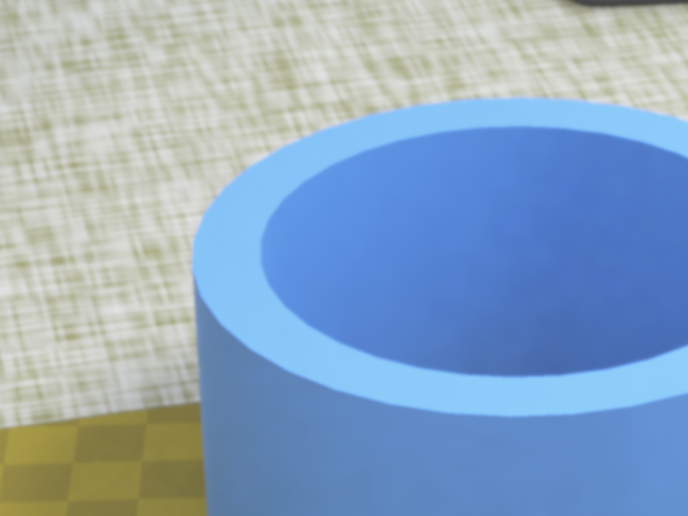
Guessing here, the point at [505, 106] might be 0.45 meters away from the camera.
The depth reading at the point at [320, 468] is 0.45 meters.
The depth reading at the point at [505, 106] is 0.51 meters.
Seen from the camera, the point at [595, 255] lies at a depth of 0.51 meters.
